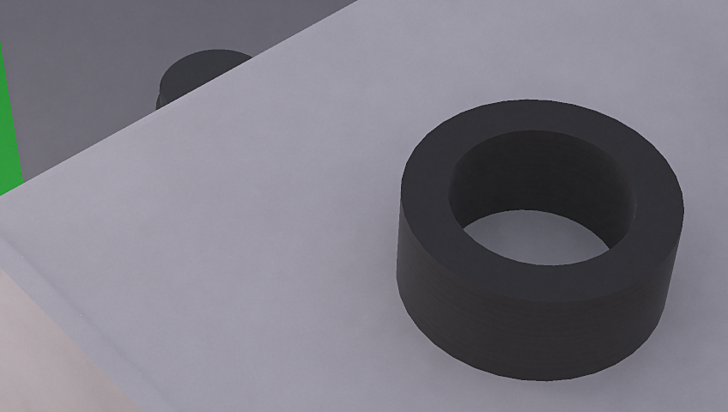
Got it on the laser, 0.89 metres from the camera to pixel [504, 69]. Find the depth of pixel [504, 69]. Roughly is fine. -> Measured from the camera, pixel [504, 69] is 0.89 metres away.
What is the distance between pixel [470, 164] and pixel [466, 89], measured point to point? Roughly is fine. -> The segment joining pixel [470, 164] and pixel [466, 89] has a length of 0.1 metres.
